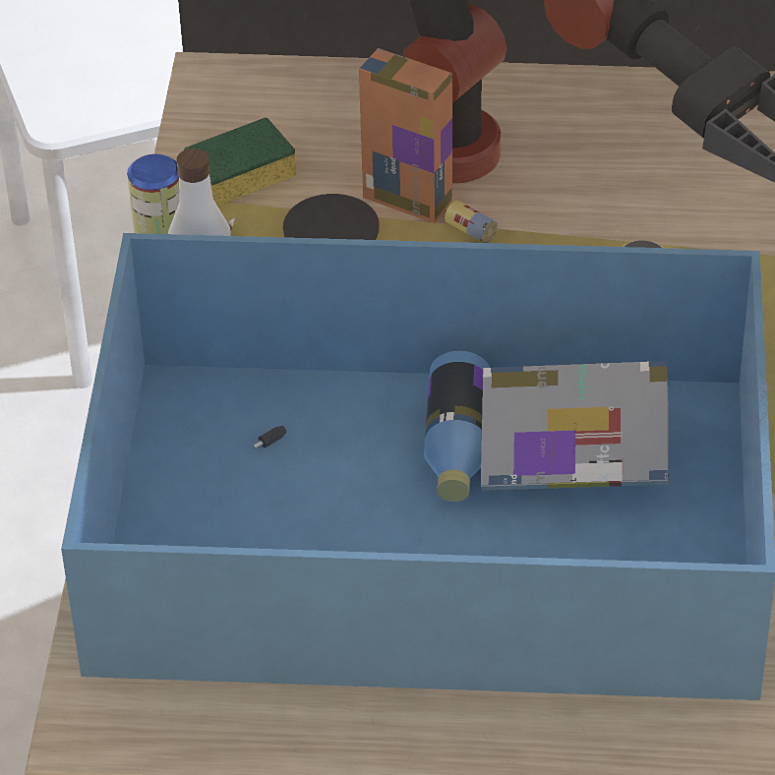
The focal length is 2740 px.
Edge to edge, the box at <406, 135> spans 0.1 m.
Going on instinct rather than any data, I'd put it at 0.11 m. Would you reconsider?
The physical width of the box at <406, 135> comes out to 0.1 m.
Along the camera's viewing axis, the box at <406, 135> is 2.79 m out.
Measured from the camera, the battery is 2.82 m away.
